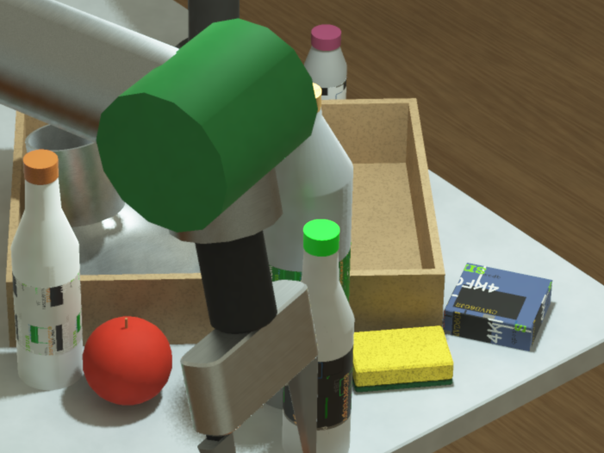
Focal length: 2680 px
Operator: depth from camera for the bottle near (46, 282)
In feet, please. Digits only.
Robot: 7.7
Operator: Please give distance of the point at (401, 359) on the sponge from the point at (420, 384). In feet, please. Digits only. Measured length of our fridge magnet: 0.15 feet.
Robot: 0.1
